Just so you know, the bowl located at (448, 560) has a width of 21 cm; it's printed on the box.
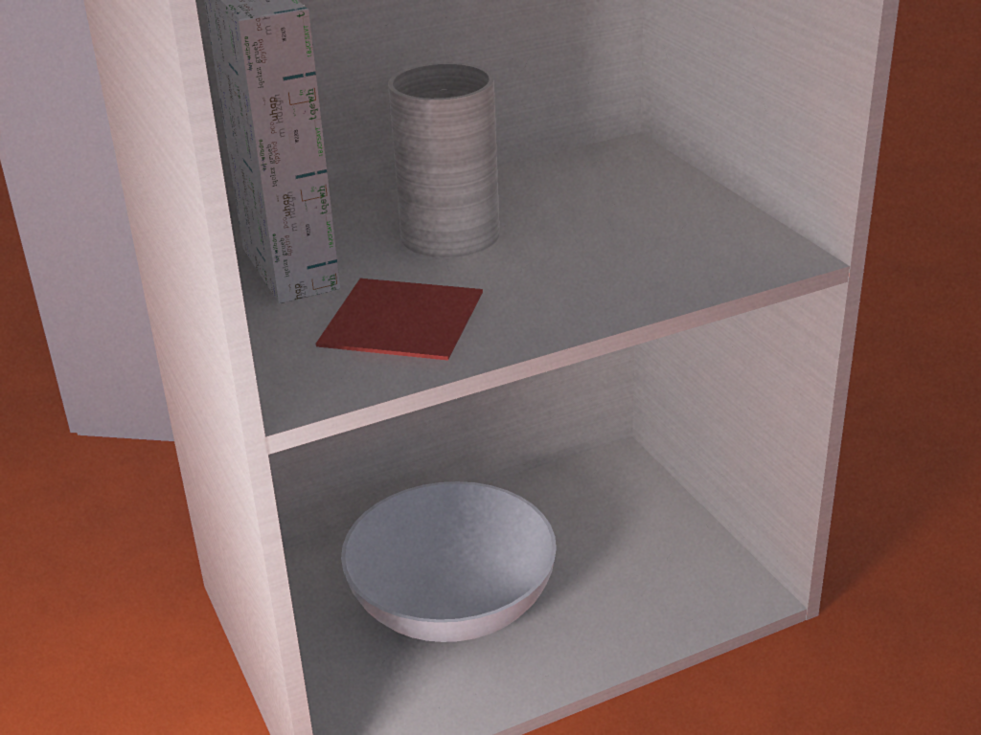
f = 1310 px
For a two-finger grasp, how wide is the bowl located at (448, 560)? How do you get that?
True span = 21.0 cm, as given
There's nothing to calculate: the width is 21.0 cm.
